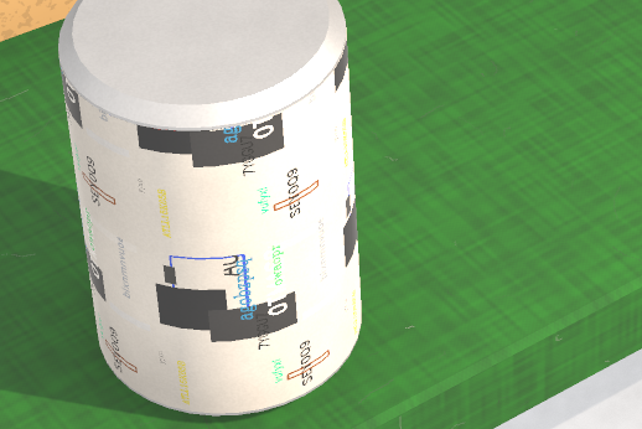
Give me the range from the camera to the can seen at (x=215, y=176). 700 mm.
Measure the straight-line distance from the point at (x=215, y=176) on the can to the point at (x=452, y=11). 209 mm.
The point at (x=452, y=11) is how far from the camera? 891 mm.
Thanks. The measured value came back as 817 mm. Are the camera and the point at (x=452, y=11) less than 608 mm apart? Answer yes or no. No.
